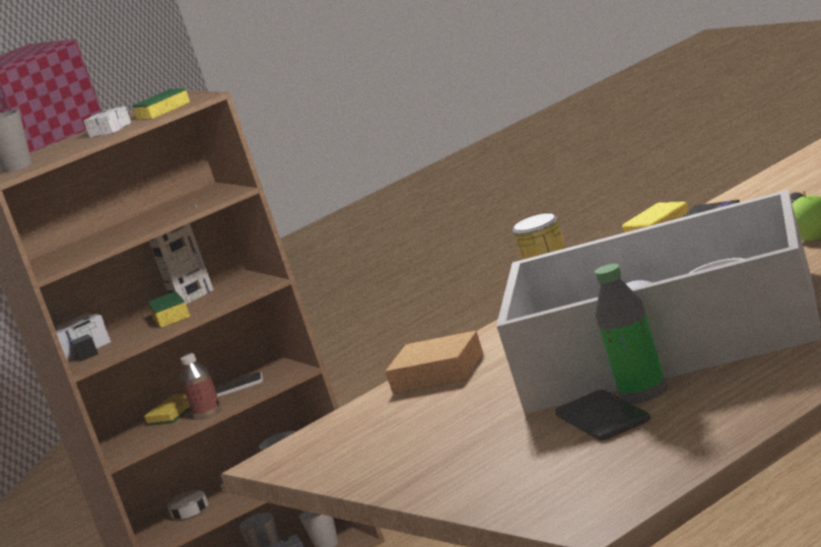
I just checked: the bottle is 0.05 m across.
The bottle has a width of 0.05 m.
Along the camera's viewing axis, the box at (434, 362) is 2.46 m out.
